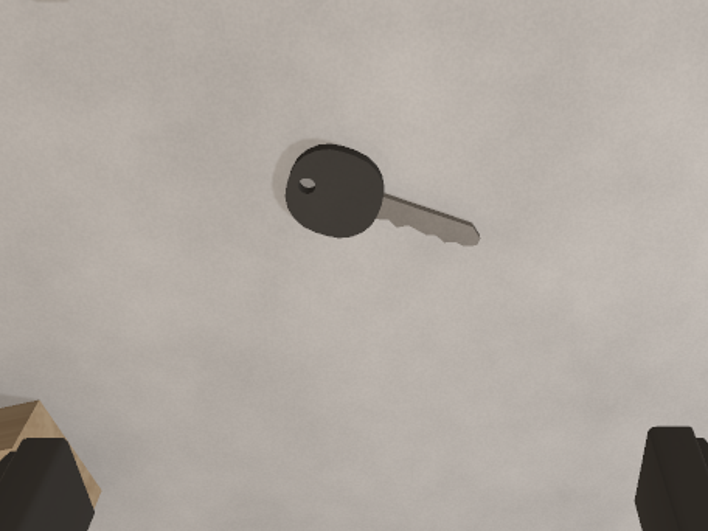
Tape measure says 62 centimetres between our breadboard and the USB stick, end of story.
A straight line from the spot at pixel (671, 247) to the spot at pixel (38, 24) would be 15.3 centimetres long.
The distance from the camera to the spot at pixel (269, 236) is 20.7 centimetres.
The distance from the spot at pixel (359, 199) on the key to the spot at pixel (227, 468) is 10.1 centimetres.
